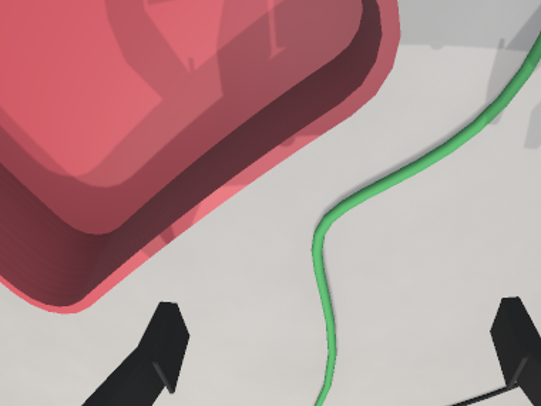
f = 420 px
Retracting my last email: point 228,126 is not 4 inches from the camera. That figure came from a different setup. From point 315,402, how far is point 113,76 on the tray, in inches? 9 inches
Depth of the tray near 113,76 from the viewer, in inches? 6 inches
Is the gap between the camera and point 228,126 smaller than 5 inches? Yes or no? No
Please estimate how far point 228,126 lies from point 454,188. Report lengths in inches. 4 inches
